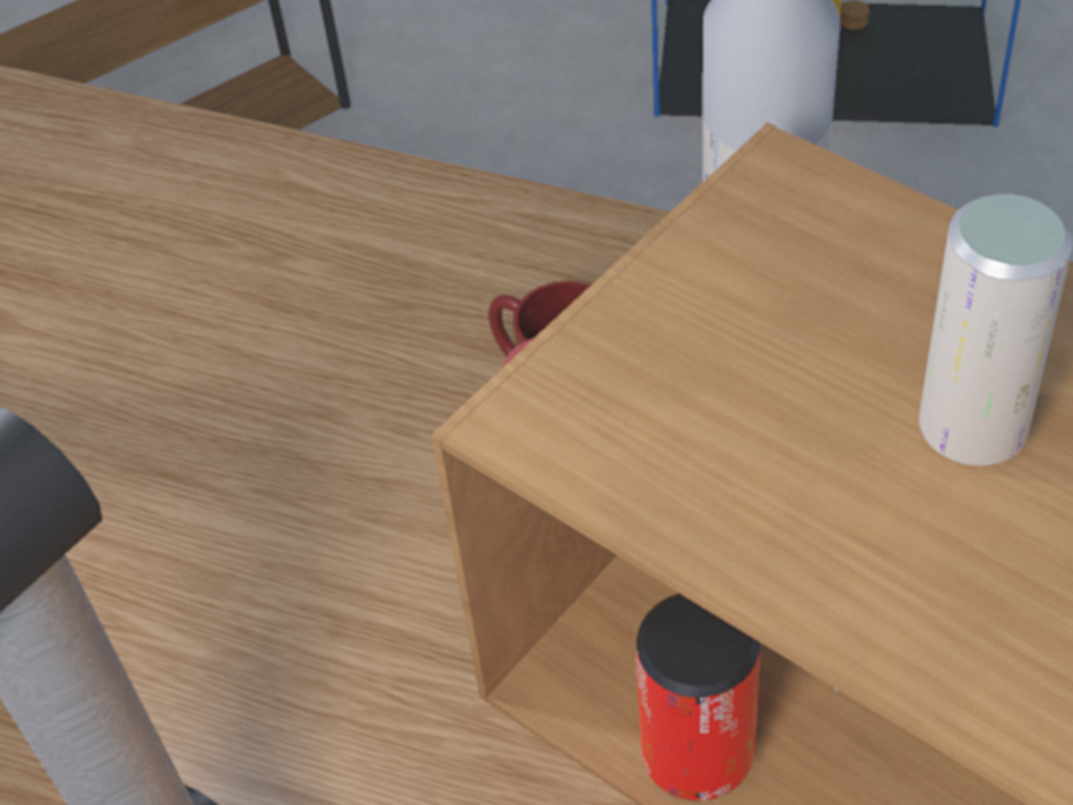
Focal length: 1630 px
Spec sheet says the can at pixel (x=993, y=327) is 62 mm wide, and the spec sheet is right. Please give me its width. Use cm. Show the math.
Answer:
True size = 6.2 cm (from the question)
No estimate is needed, so the answer is 6.2 cm.
